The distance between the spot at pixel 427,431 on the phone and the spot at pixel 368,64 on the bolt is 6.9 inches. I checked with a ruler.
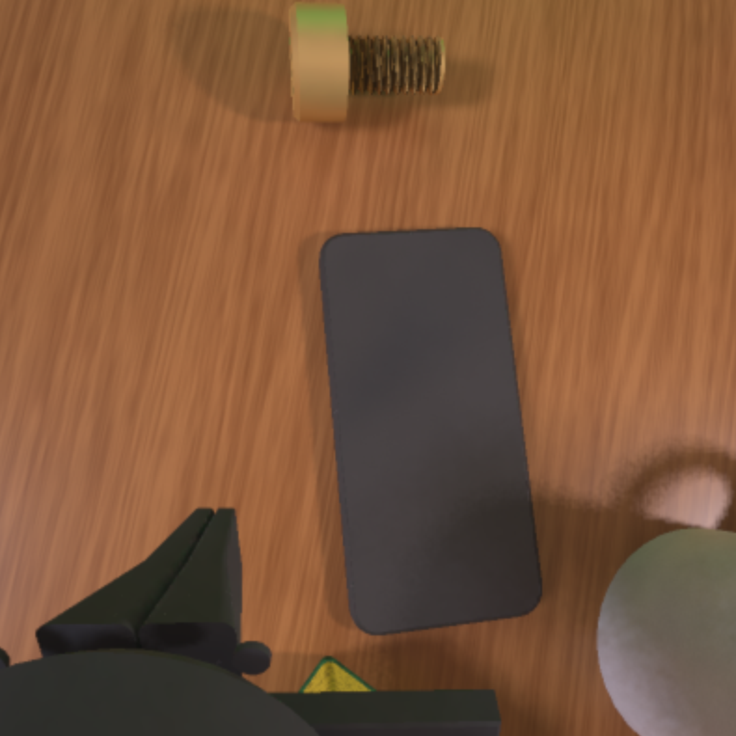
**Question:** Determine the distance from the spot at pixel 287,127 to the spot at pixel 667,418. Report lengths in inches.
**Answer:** 9.7 inches

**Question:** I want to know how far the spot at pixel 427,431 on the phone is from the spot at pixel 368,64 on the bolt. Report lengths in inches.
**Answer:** I'll go with the given 6.9 inches.

